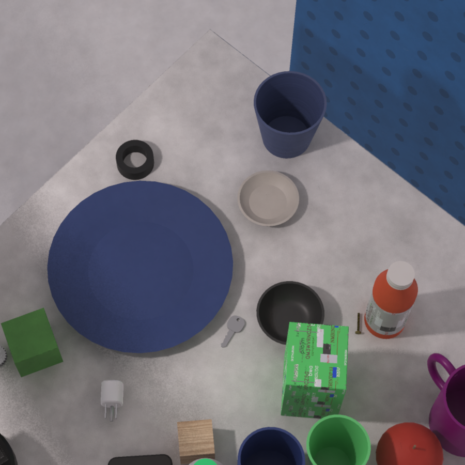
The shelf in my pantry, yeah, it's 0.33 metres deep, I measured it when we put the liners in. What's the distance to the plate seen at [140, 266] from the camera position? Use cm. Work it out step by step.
Physical size ~ 23.1 cm
Endpoints: (47, 276), (232, 257)
Size in the image = sqrt((232 - 47)**2 + (276 - 257)**2) = 186 px
Focal length ~ 1270 px
Distance from the camera = focal length * physical size / size in the image = 1270 * 23.1 / 186 = 157.7 cm
